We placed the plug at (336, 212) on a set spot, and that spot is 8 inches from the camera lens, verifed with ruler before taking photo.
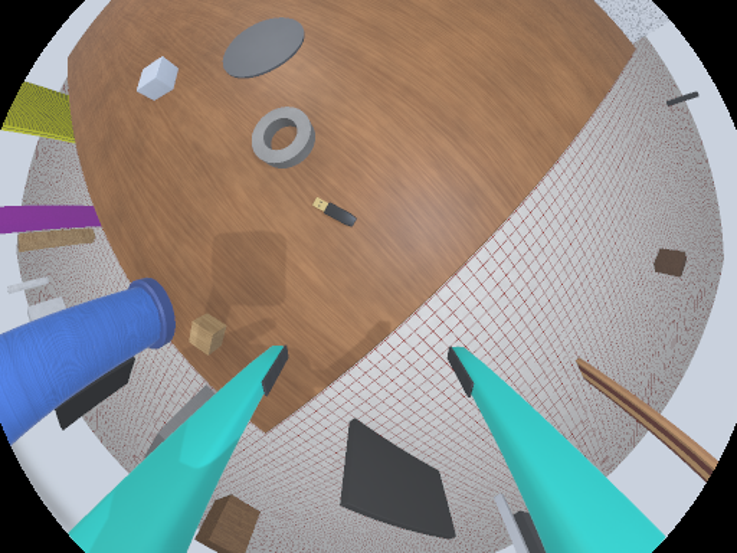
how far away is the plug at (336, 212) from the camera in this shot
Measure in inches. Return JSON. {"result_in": 8}
